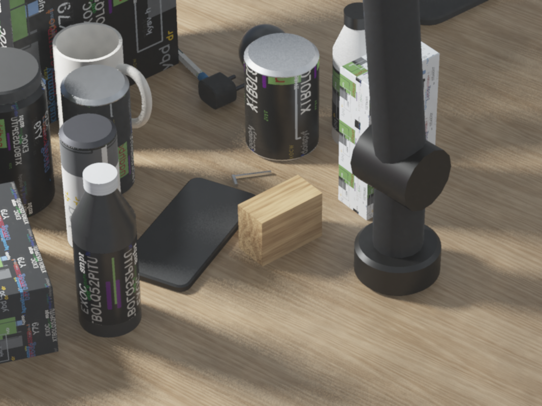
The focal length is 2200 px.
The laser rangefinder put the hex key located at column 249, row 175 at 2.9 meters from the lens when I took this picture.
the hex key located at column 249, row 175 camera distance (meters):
2.9
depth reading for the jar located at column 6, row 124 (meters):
2.73
